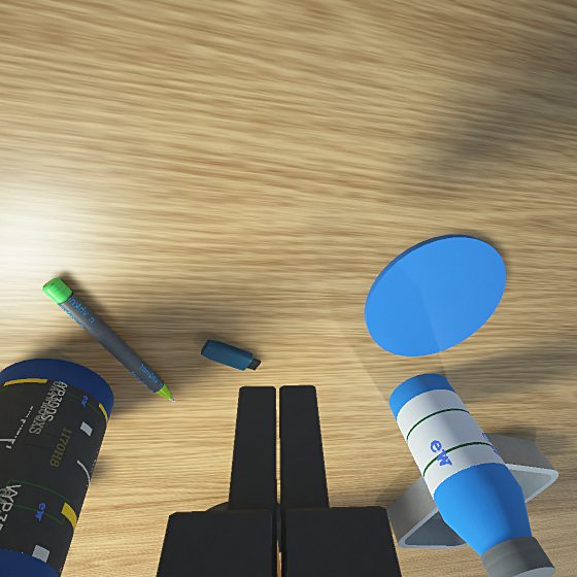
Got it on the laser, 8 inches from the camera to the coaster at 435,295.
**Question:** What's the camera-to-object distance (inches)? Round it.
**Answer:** No need to estimate: it's 8 inches.

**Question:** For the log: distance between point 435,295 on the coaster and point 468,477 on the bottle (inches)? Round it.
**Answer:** Straight line: 4 inches.

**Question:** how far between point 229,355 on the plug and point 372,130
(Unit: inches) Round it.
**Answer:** It comes to 5 inches.

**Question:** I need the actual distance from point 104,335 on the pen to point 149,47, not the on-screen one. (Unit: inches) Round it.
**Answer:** Straight line: 5 inches.

